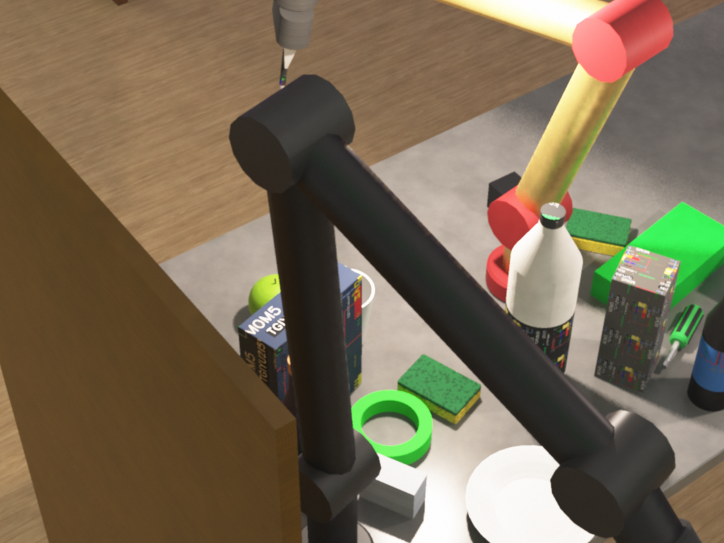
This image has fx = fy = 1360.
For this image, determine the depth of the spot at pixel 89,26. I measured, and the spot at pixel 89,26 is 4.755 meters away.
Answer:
4.755 meters
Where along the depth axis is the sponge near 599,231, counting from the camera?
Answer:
2.347 meters
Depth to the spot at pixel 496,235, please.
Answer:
2.206 meters
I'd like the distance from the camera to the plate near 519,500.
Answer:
1.976 meters
